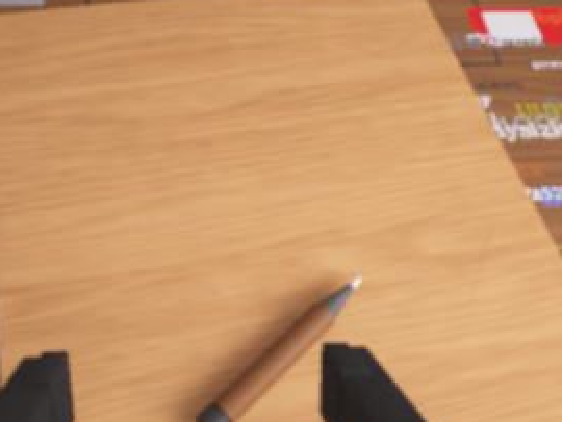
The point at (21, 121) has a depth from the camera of 22.8 centimetres.
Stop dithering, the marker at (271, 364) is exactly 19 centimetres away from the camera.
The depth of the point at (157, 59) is 26.3 centimetres.
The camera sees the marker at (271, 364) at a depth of 19 centimetres.
